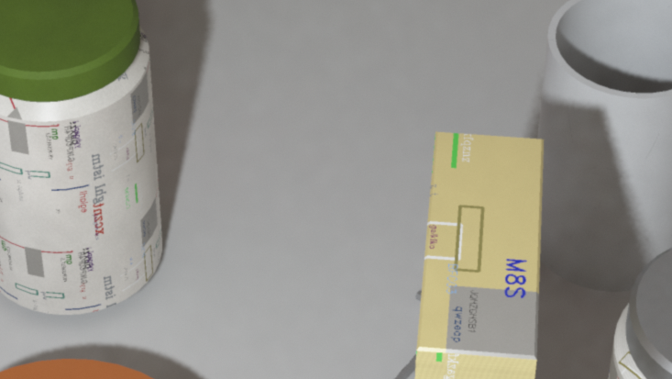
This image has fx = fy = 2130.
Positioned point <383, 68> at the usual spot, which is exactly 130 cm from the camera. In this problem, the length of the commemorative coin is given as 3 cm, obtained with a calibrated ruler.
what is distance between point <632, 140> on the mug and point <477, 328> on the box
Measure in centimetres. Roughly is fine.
approximately 29 cm

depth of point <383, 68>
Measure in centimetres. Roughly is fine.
130 cm

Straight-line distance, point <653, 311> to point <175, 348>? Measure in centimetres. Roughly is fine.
approximately 33 cm

